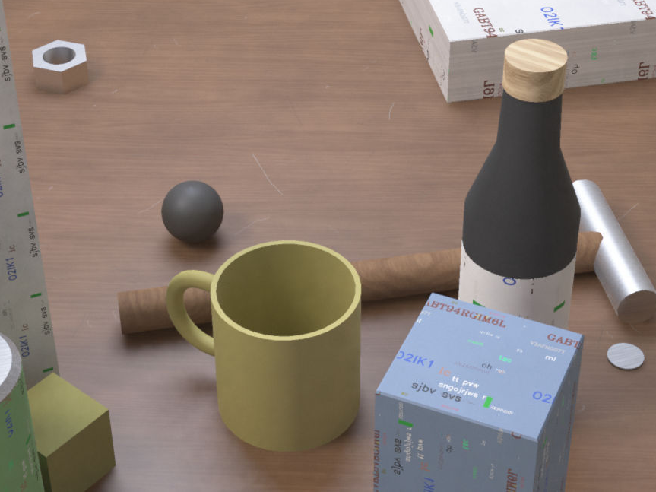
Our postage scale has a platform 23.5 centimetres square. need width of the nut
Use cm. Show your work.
Distance ~ 110.9 cm
Edges: (34, 70), (86, 64)
Span in pixels = sqrt((86 - 34)**2 + (70 - 64)**2) = 52 px
Focal length ~ 1510 px
Physical span = distance * span in pixels / focal length = 110.9 * 52 / 1510 = 3.8 cm
